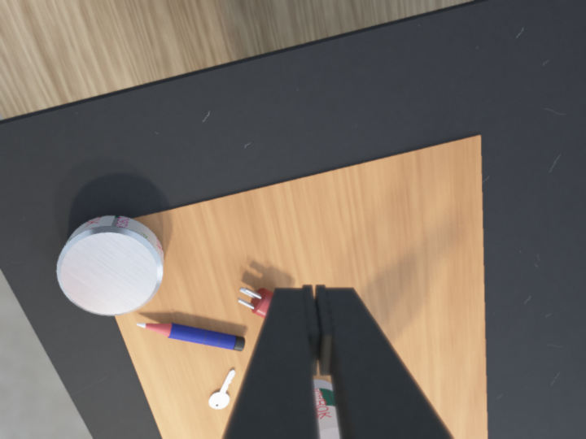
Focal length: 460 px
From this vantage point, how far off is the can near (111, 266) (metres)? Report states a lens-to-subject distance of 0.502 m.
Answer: 0.502 m
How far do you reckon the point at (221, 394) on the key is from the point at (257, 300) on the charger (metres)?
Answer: about 0.163 m
